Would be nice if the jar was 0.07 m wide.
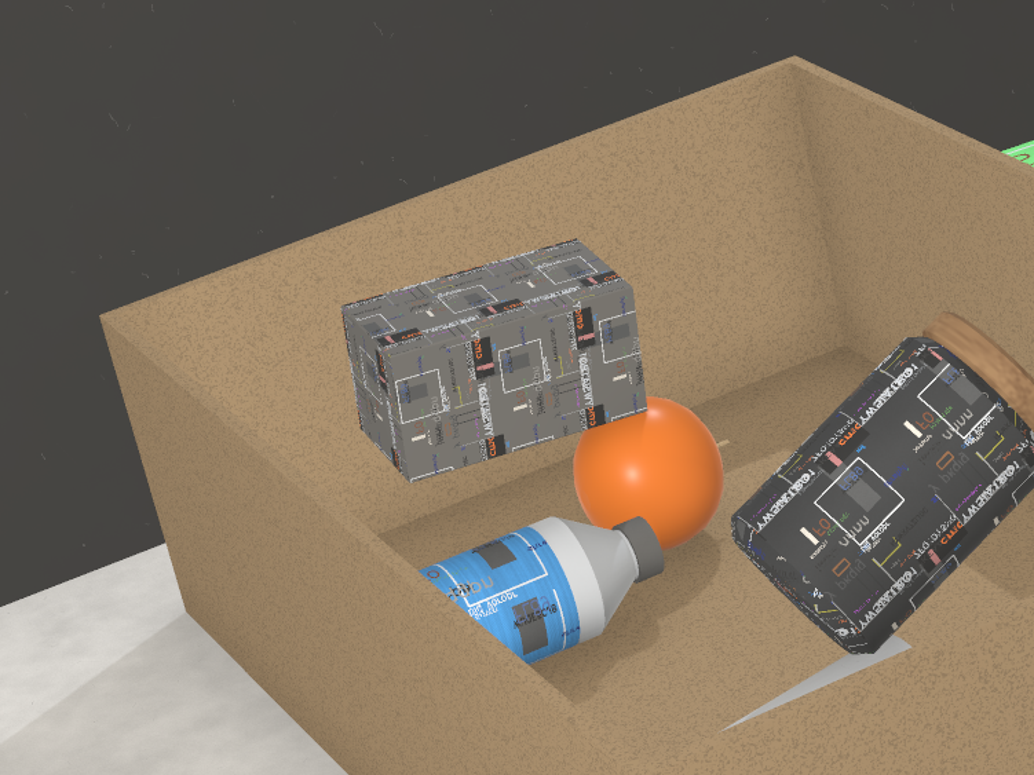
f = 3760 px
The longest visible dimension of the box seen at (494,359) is 0.14 m.
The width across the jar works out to 0.08 m.
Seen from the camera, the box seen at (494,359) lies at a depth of 1.8 m.
